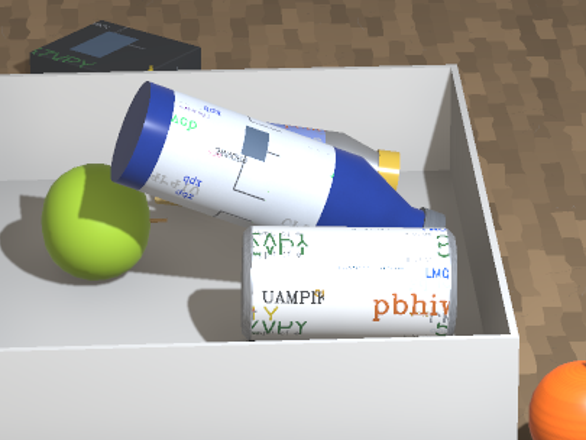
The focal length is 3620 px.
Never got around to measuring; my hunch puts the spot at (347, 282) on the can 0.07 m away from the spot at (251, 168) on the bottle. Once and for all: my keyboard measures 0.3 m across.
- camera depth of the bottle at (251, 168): 2.1 m.
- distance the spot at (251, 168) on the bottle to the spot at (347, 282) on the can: 0.09 m.
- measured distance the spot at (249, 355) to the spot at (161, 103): 0.2 m.
